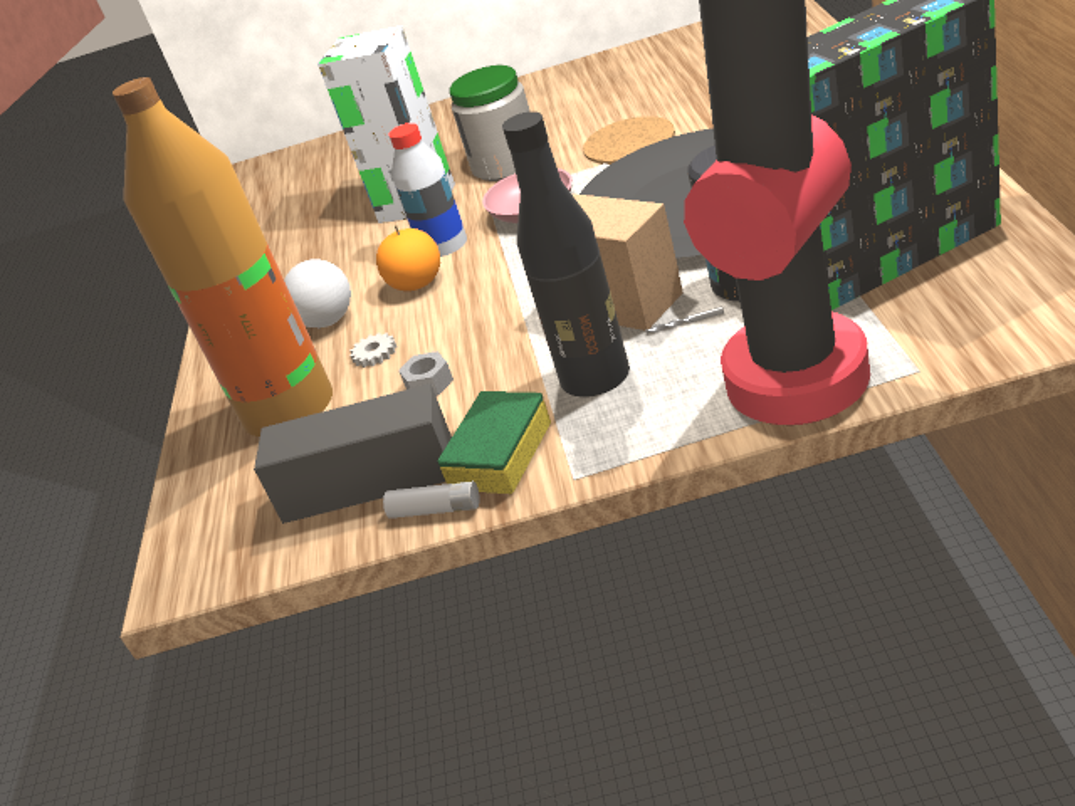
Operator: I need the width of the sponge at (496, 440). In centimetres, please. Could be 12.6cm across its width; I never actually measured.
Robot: I'd estimate 6.2 cm.
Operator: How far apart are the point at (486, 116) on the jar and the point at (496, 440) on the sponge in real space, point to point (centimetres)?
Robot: Just about 50.9 cm.
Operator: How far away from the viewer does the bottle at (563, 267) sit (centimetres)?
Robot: Roughly 88.4 cm.
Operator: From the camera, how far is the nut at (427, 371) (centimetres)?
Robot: About 104 cm from the camera.
